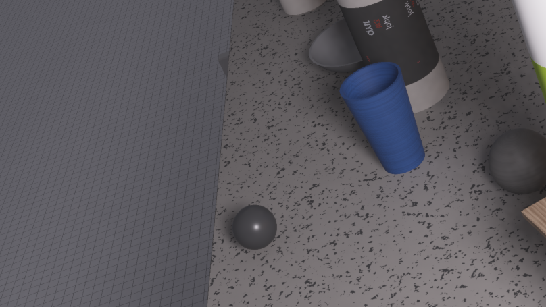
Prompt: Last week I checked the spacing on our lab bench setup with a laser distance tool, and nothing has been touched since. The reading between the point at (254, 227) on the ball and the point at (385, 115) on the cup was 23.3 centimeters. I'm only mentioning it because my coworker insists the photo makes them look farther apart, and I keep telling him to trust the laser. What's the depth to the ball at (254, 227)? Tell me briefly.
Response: That's 146.6 centimeters.

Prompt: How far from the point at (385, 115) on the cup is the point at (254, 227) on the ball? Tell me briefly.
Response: Straight line: 23.3 centimeters.

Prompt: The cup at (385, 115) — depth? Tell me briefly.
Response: 144.7 centimeters from the camera.

